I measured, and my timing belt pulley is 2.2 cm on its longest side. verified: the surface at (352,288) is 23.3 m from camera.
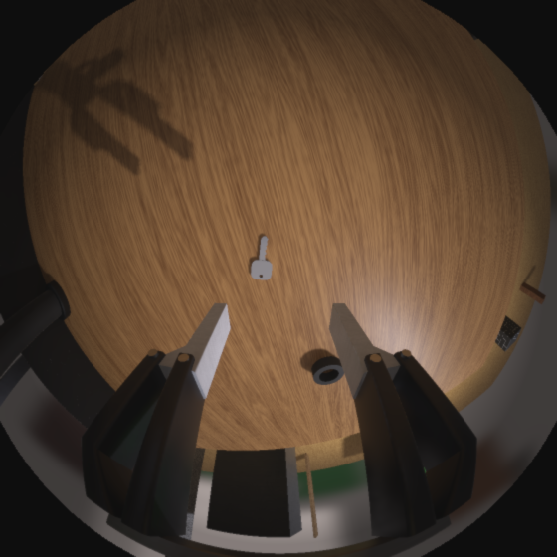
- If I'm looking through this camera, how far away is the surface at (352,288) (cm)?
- Roughly 23.3 cm. The 23.3 m figure must have the wrong number or unit.
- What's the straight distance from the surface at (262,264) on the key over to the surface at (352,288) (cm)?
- approx 11.7 cm
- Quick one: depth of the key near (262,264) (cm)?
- Looks like 21.4 cm.
